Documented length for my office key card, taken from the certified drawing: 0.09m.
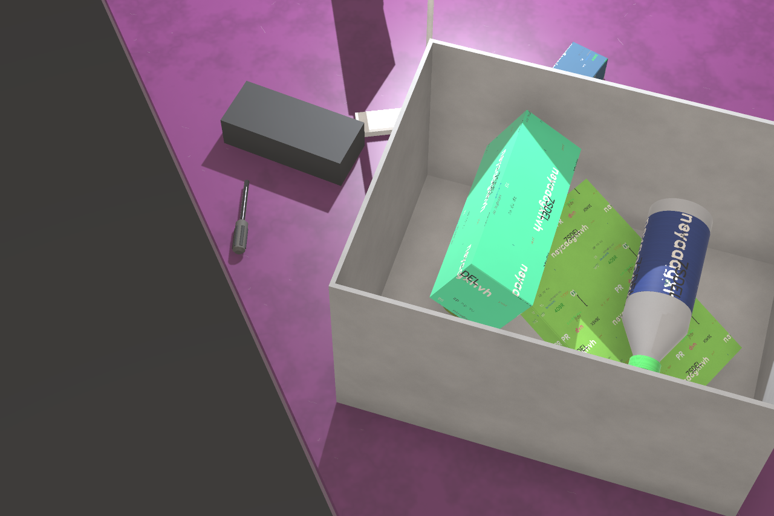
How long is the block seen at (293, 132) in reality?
0.15m, roughly.

